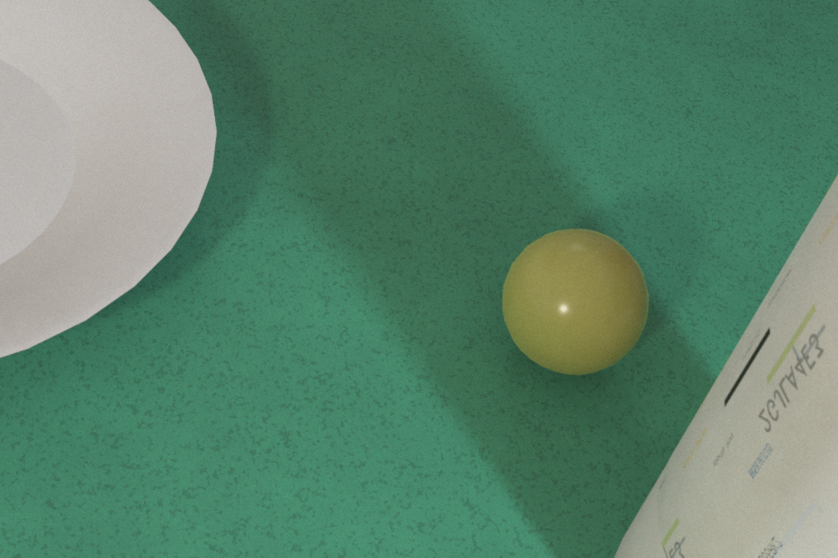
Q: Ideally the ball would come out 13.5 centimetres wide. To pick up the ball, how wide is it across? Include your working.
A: Depth: about 37.6 cm
Endpoints: (502, 301), (648, 301)
Span in the image = 648 - 502 = 146 px
Focal length: about 1310 px
Physical span = depth * span in the image / focal length = 37.6 * 146 / 1310 = 4.2 cm
